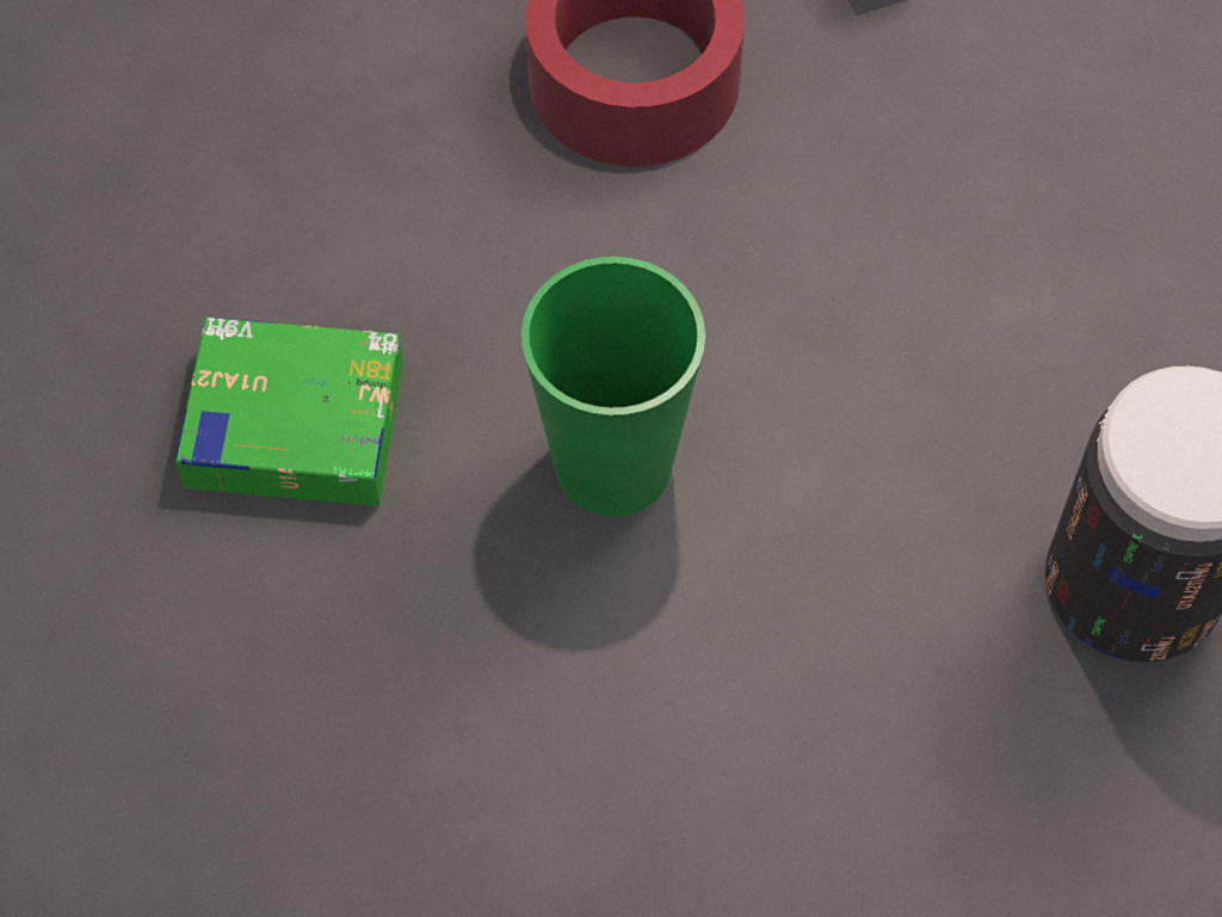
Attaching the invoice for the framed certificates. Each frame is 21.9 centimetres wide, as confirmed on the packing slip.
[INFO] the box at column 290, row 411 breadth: 9.1 centimetres.
